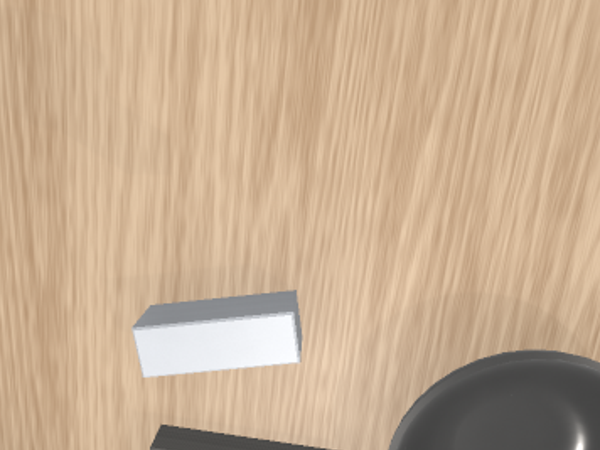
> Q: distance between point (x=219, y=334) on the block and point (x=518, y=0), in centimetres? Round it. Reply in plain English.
About 16 centimetres, straight-line.
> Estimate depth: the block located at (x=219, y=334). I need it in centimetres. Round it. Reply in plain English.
20 centimetres.
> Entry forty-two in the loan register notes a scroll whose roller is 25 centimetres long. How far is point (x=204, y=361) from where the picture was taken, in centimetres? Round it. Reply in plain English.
That's 21 centimetres.
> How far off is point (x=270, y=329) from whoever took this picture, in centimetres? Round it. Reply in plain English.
20 centimetres from the camera.
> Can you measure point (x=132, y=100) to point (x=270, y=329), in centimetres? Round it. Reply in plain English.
roughly 10 centimetres
